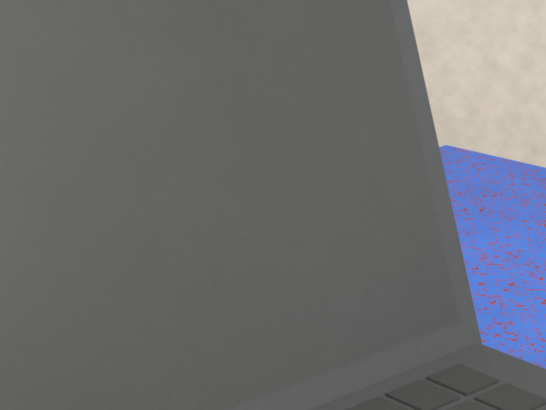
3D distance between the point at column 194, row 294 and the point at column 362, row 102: 3.7 inches
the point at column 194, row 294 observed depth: 15 inches
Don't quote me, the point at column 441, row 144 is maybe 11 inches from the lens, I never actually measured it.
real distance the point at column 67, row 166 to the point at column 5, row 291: 1.5 inches
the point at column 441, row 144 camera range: 139.6 inches
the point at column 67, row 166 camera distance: 14.1 inches
